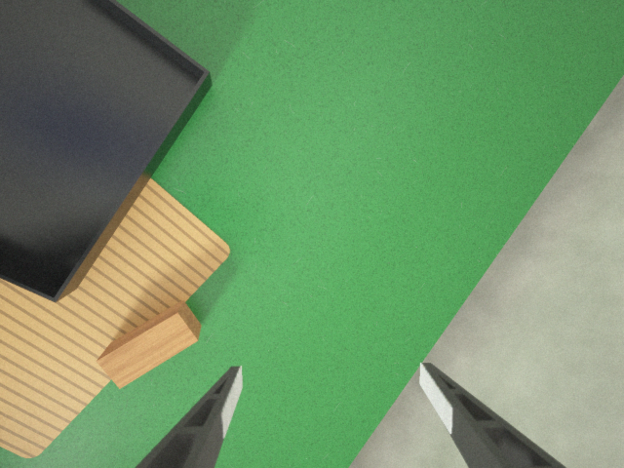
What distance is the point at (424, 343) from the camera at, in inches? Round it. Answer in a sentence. The point at (424, 343) sits about 14 inches away.
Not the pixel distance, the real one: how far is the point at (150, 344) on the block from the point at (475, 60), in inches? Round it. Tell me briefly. Around 17 inches.
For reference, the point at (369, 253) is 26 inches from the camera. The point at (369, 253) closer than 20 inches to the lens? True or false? false
